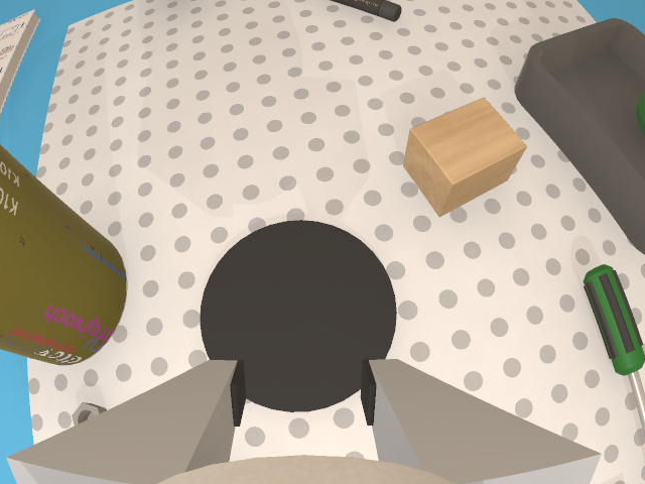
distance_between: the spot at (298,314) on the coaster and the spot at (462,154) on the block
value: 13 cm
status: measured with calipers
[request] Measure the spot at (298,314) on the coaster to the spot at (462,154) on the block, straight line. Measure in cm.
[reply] It comes to 13 cm.
